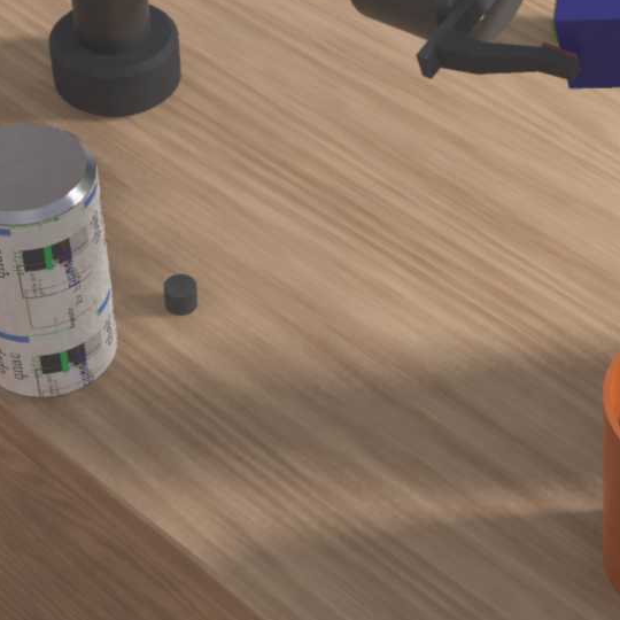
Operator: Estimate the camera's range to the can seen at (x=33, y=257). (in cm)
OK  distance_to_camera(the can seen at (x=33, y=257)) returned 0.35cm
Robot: I think there's been a mix-up: it looks like 74.9cm, not 0.35cm.
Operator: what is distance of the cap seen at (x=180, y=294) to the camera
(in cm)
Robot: 85cm.
